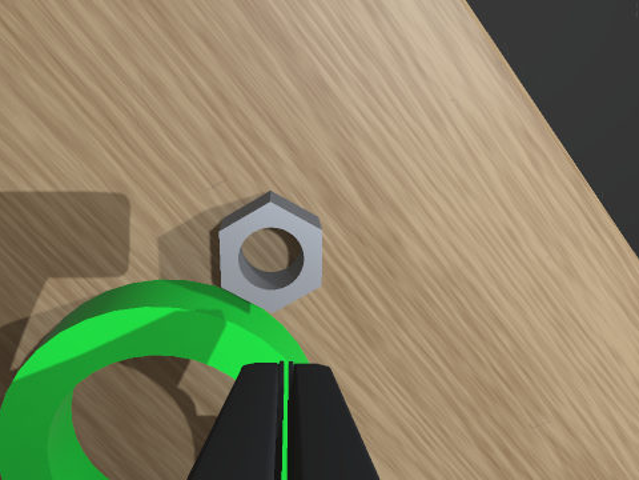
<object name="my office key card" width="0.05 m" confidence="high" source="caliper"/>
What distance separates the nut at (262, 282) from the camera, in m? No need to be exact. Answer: 0.19 m.
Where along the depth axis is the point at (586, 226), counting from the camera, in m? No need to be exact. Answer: 0.21 m.
